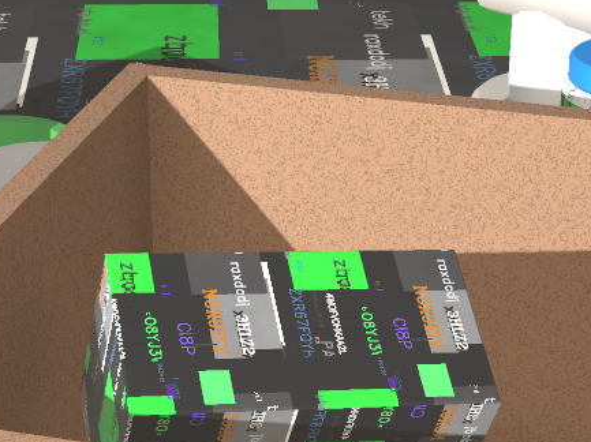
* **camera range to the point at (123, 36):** 1325 mm.
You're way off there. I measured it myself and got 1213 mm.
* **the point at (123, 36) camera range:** 1213 mm.
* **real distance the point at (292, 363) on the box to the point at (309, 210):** 158 mm.
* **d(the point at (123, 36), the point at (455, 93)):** 232 mm.
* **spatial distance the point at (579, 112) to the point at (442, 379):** 149 mm.
